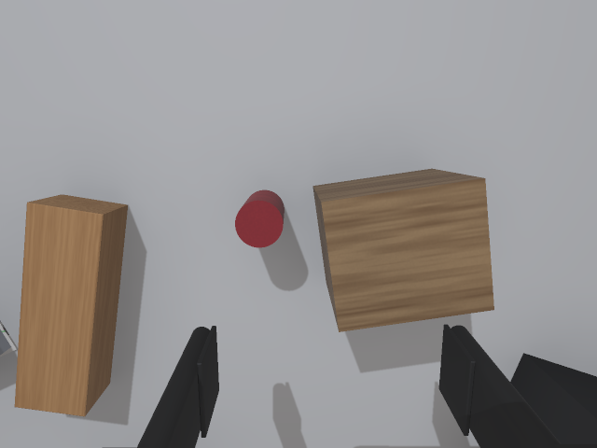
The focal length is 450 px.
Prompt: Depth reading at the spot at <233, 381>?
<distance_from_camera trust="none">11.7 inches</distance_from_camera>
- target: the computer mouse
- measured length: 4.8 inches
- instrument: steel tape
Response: Approximately 8.3 inches.

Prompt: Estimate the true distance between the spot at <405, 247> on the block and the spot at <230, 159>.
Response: Roughly 3.4 inches.

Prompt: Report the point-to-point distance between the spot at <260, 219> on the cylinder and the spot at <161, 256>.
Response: Estimated: 2.5 inches.

